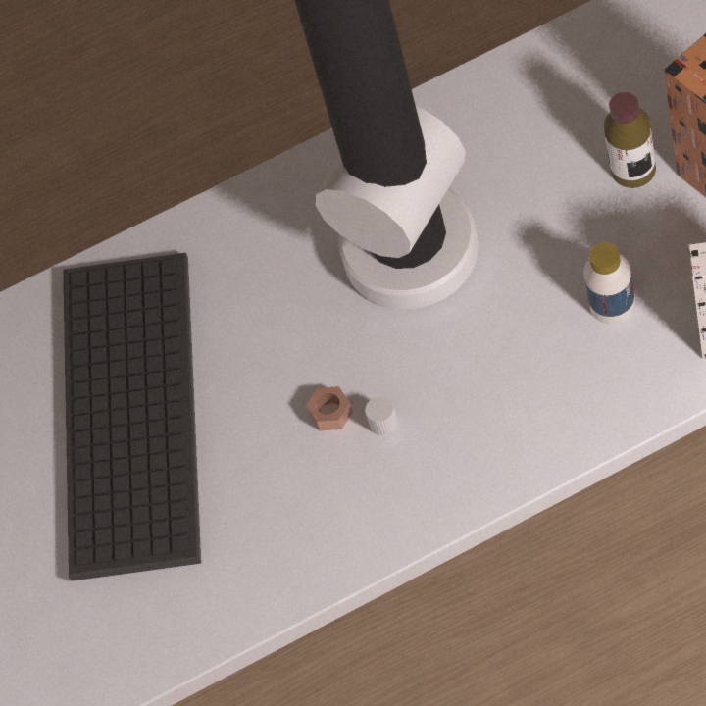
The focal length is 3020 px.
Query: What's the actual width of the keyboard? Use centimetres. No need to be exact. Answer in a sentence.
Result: The width across the keyboard works out to 13 centimeters.
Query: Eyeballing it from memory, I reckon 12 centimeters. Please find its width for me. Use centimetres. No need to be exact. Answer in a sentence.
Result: The width of the keyboard is 13 centimeters.
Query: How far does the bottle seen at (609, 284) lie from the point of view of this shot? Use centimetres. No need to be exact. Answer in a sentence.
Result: The bottle seen at (609, 284) sits 301 centimeters from the camera.
